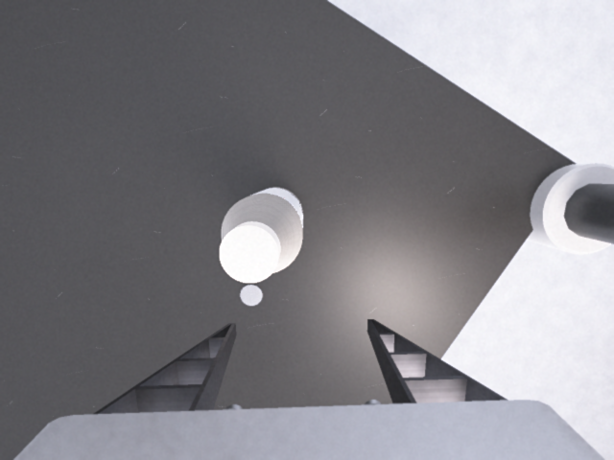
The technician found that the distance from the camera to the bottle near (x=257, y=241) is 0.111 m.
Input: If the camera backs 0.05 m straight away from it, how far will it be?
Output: 0.161 m
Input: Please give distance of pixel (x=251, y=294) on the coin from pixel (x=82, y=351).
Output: 0.146 m
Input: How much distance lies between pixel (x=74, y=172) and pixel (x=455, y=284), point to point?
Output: 0.297 m
